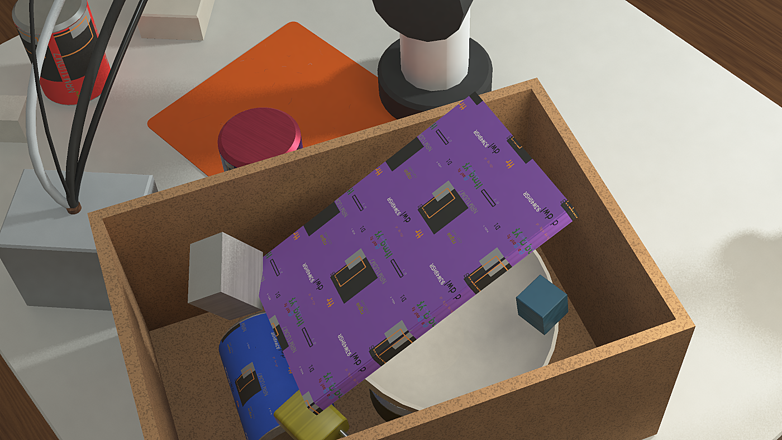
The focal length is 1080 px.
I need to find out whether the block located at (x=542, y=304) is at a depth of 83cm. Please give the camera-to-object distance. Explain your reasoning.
Real span ≈ 3.6 cm
Edge pixels: (526, 288), (559, 321)
Span in pixels = √((559 - 526)² + (321 - 288)²) = 47 px
Depth = focal length × real span / span in pixels = 1080 × 3.6 / 47 = 82.7 cm
